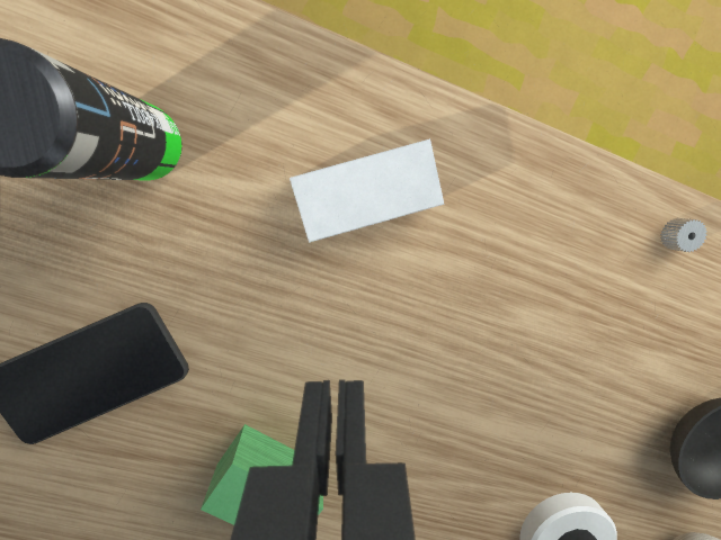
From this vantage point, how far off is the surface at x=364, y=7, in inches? ~40.5 inches
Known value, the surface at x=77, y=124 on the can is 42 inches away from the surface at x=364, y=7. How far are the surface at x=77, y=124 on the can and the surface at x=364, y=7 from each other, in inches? 42 inches
